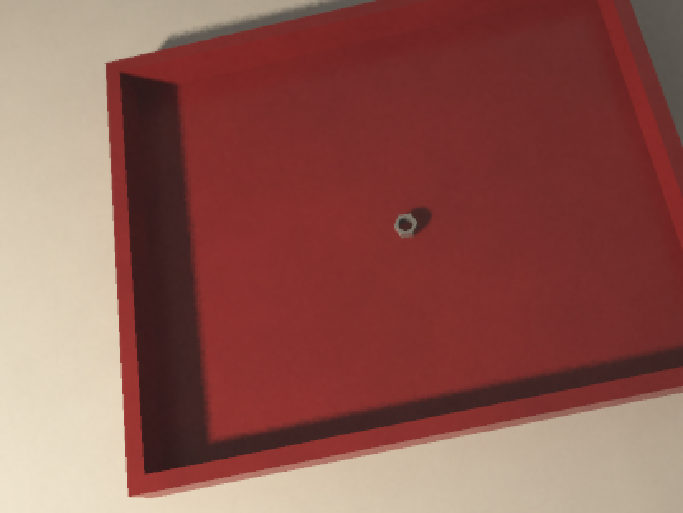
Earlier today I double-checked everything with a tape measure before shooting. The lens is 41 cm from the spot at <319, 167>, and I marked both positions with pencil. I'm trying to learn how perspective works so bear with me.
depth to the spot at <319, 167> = 41 cm.
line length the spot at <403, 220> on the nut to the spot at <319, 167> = 6 cm.
